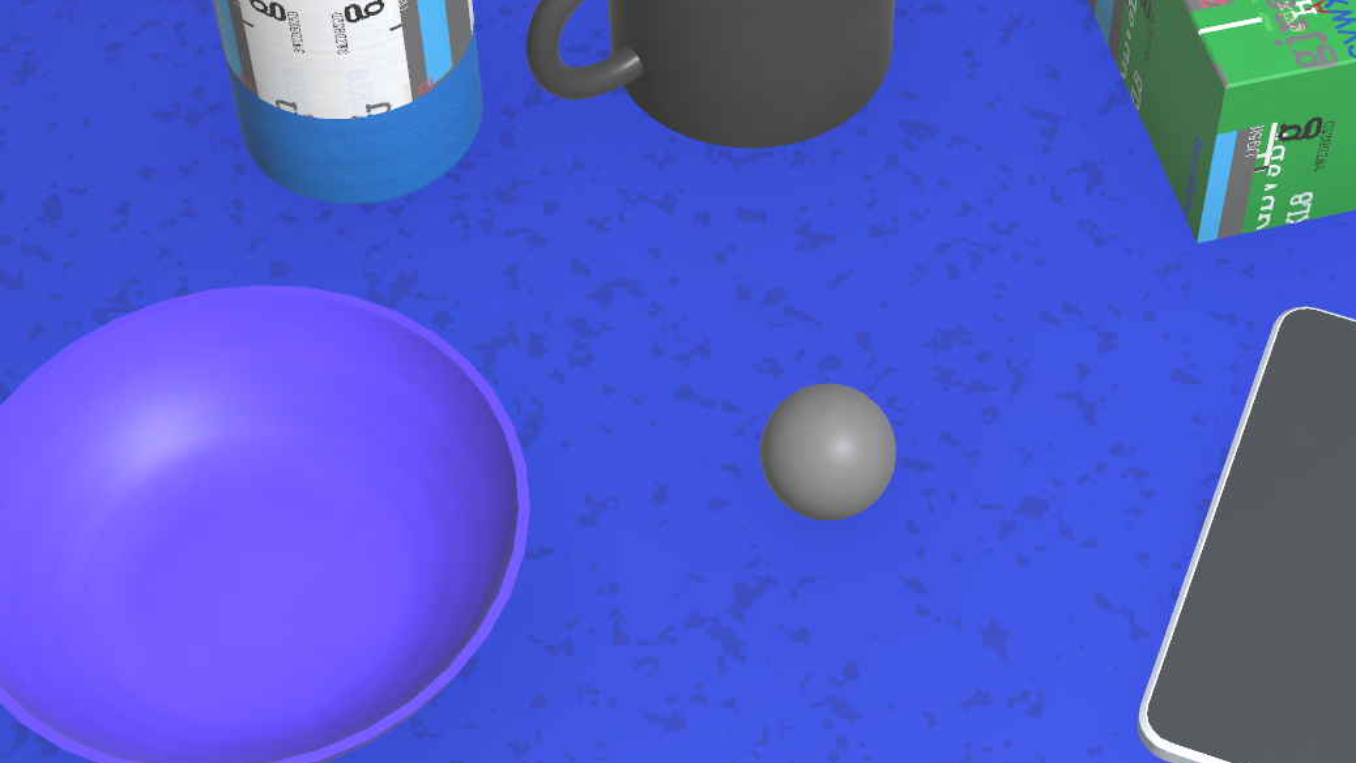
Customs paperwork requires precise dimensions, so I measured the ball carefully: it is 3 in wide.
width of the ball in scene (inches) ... 3
